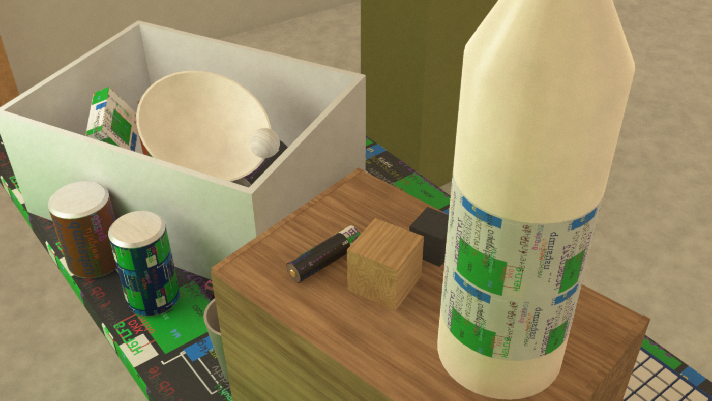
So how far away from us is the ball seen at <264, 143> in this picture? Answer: approx. 99.9 cm
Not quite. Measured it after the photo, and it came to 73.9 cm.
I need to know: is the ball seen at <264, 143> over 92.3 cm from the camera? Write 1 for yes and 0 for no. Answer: 0
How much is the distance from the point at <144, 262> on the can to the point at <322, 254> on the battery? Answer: approx. 27.4 cm
